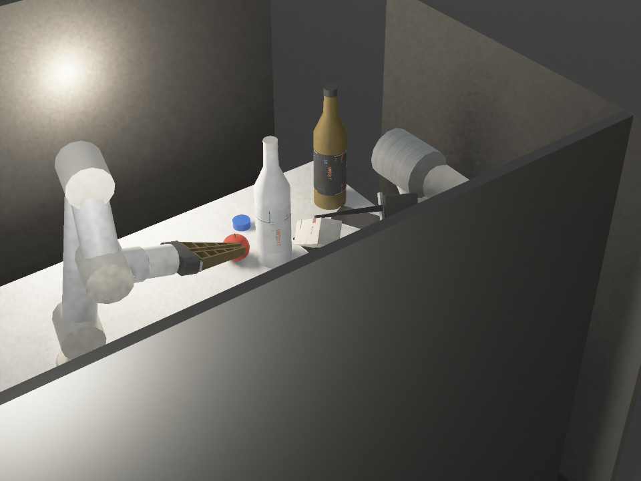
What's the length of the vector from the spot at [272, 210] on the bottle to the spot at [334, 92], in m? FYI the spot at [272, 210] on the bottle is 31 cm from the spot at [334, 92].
The answer is 0.31 m.
